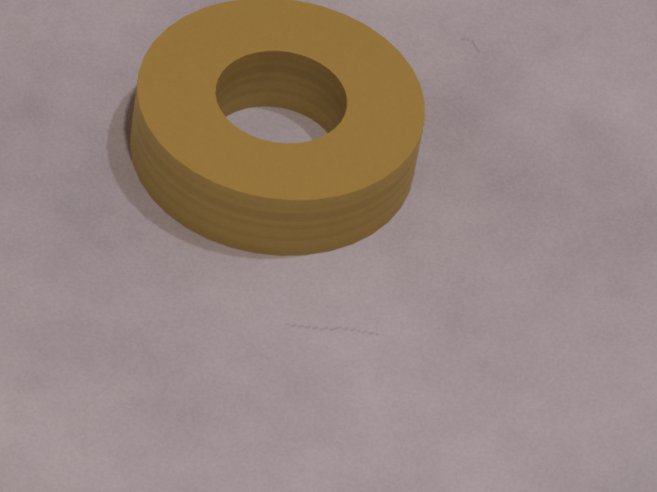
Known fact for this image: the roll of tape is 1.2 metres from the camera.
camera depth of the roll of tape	1.2 metres
